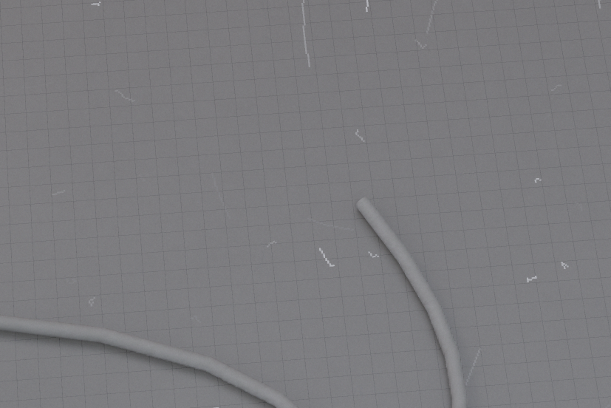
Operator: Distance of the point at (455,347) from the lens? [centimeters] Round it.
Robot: Roughly 104 centimetres.
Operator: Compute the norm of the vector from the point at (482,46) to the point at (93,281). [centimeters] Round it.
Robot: About 21 centimetres apart.
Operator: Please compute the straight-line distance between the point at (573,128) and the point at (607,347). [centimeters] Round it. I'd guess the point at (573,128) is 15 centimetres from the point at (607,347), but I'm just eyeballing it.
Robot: 11 centimetres or so.
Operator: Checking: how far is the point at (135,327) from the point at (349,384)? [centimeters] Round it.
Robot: My estimate is 9 centimetres.
